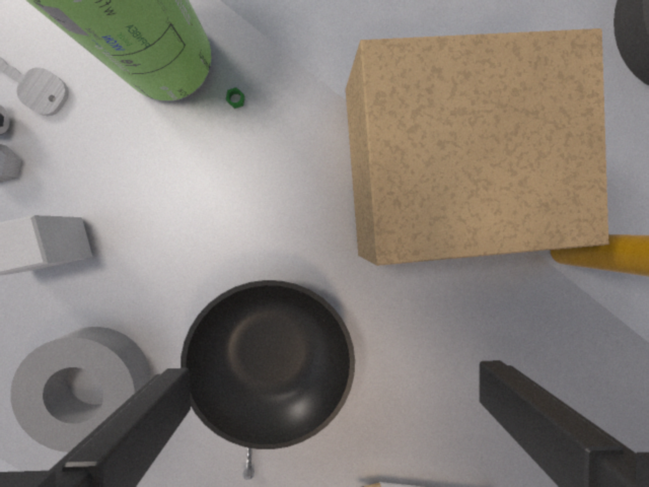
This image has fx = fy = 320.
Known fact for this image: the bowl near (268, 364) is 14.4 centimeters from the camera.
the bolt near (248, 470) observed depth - 14.5 centimeters.
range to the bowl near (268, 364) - 14.4 centimeters.
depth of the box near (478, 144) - 10.8 centimeters.
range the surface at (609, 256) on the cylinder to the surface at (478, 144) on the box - 7.1 centimeters.
